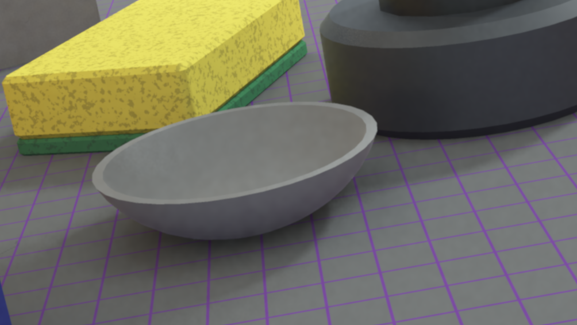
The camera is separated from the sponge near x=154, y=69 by 448mm.
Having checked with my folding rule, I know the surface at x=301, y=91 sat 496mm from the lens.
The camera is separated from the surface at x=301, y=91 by 496mm.
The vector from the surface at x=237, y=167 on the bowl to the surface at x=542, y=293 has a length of 130mm.
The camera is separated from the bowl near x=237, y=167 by 409mm.
